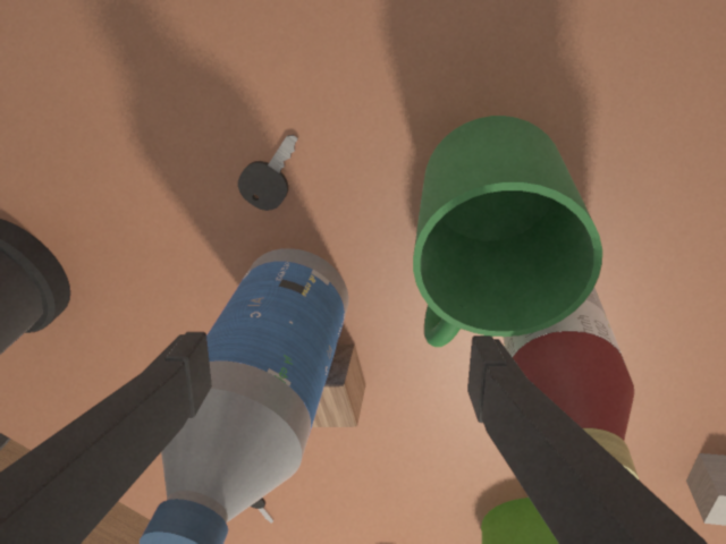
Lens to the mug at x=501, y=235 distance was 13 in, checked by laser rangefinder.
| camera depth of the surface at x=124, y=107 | 12.9 in |
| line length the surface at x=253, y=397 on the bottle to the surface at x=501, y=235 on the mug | 7.5 in |
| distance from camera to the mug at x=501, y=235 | 13 in |
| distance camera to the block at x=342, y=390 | 14.8 in |
